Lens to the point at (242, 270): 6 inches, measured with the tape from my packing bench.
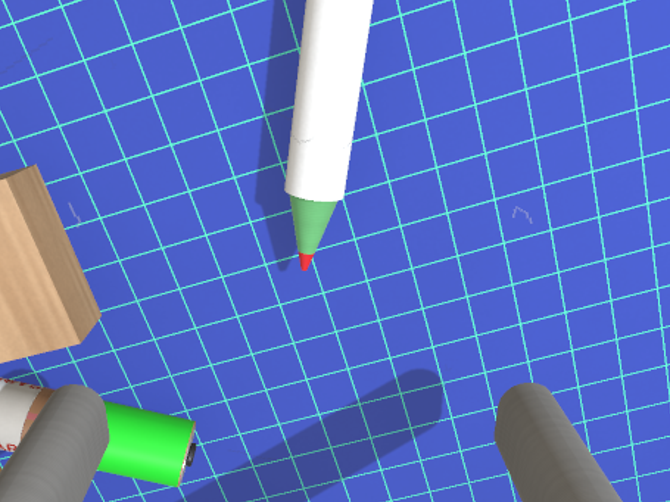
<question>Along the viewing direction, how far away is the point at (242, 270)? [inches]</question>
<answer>6 inches.</answer>
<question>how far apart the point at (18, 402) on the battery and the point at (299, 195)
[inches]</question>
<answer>3.5 inches.</answer>
